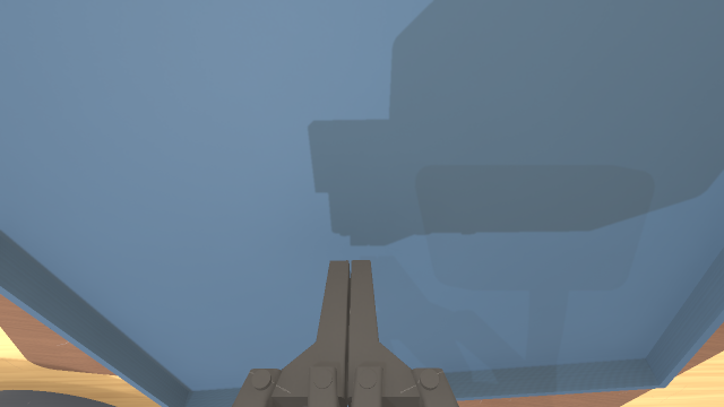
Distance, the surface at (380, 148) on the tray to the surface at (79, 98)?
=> About 83 mm.
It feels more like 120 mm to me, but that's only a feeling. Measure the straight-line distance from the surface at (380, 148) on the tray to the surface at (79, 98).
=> About 83 mm.
